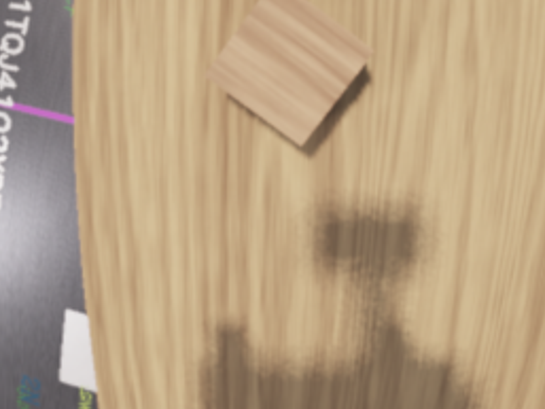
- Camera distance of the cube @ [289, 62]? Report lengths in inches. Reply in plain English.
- It's roughly 7.1 in from the lens.
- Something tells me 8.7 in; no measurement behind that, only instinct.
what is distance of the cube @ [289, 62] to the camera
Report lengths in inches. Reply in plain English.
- It's about 7.1 in away.
